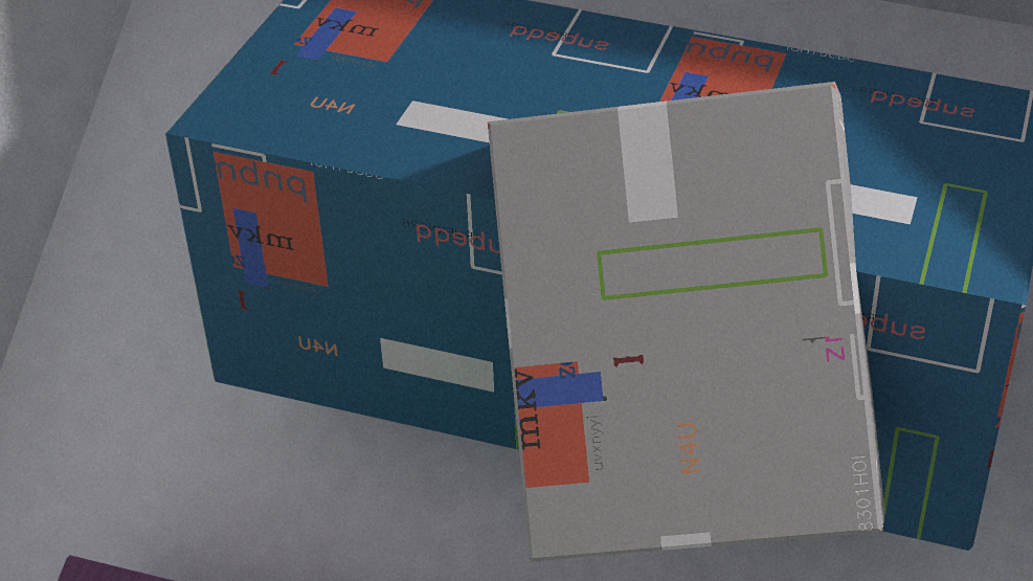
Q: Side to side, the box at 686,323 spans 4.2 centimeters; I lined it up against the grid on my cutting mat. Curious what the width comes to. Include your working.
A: Real size = 4.2 cm (given)
No estimate is needed, so the answer is 4.2 cm.
